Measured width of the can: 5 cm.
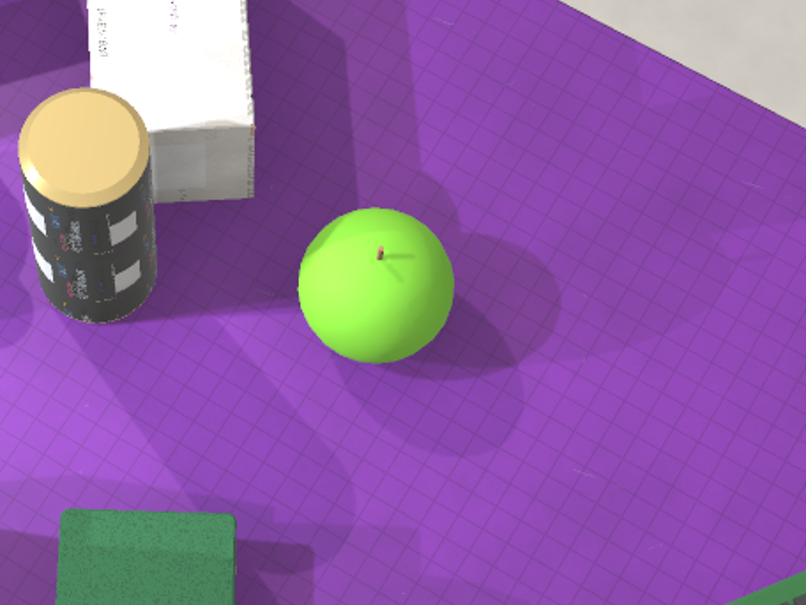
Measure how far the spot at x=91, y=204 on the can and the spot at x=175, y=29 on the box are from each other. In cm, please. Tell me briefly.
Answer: I get 12.3 cm.
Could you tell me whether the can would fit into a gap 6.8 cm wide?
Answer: Yes.
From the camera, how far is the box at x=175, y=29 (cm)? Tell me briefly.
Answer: The camera is 114.1 cm from the box at x=175, y=29.
